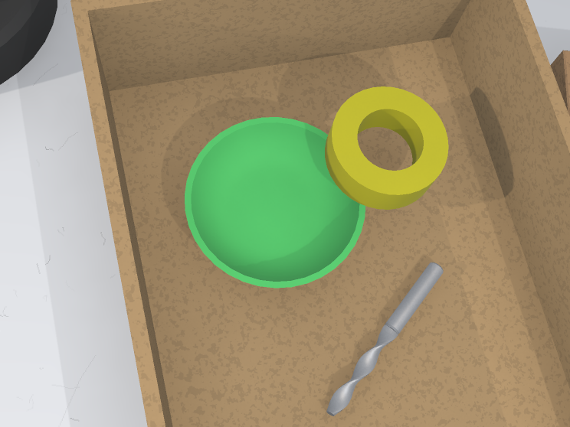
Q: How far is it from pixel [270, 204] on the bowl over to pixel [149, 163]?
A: 6.4 centimeters
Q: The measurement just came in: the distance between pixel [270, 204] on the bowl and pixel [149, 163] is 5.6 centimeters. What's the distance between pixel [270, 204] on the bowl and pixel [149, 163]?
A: 5.6 centimeters
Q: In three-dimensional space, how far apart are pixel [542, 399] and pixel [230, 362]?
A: 13.2 centimeters
